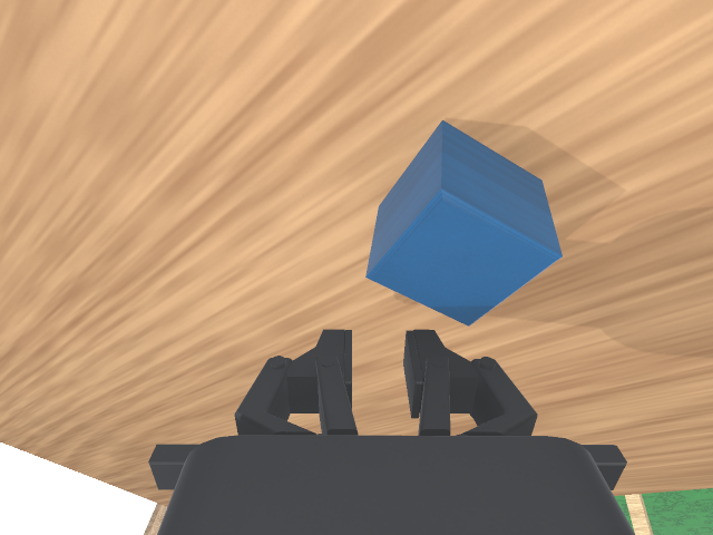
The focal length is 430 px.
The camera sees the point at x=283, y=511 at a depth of 8.4 centimeters.
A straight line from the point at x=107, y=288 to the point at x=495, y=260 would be 19 centimeters long.
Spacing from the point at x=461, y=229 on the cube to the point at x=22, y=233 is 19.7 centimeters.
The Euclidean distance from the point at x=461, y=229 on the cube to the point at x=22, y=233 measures 19.7 centimeters.
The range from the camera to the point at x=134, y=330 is 23.9 centimeters.
